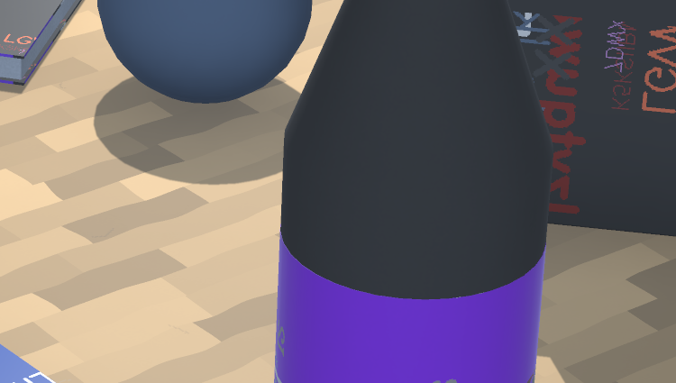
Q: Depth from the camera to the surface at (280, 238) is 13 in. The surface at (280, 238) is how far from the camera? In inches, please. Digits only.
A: 13
